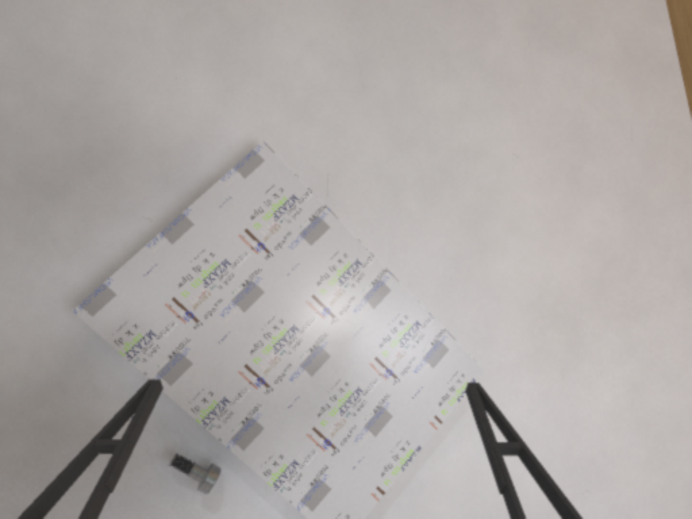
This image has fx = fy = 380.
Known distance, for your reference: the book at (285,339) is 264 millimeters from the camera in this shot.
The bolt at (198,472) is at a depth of 253 millimeters.
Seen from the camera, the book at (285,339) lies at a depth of 264 millimeters.
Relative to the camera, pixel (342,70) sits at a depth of 302 millimeters.
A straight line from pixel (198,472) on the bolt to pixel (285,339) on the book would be 104 millimeters long.
